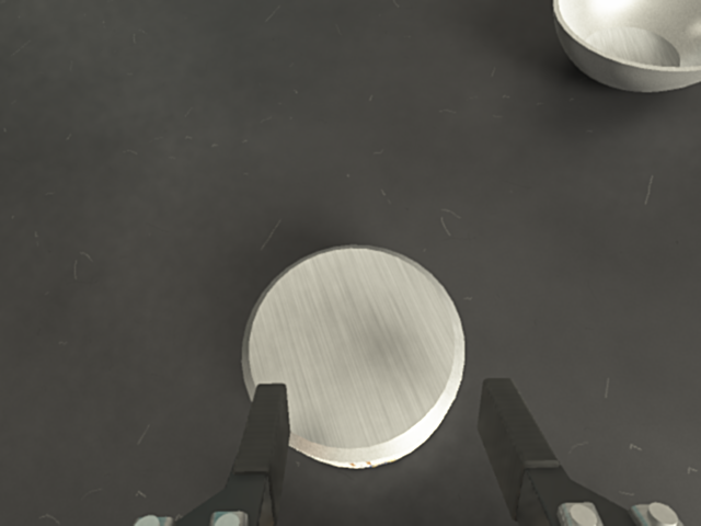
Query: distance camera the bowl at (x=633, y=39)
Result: 26.8cm.
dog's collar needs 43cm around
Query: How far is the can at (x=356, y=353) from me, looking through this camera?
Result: 15.8cm.
